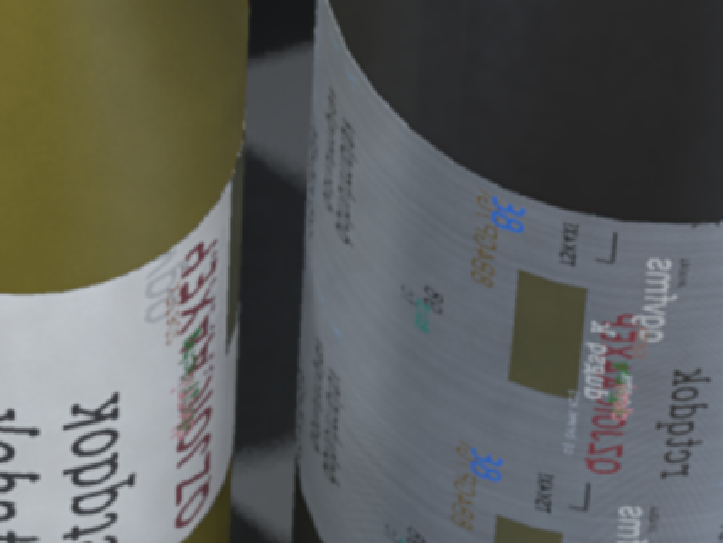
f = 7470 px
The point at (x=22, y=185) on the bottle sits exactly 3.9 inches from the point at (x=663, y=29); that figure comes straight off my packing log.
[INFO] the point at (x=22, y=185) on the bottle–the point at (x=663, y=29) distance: 3.9 inches
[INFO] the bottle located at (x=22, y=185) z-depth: 38.5 inches
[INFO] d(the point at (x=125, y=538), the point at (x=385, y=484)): 1.7 inches
